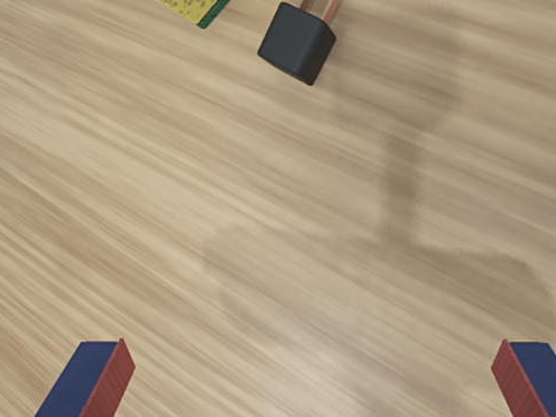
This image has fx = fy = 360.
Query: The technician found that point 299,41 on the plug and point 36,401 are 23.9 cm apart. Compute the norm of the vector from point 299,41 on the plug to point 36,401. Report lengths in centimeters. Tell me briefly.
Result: I get 23.9 cm.
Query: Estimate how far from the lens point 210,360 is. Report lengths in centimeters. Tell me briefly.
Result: That's 16.4 cm.
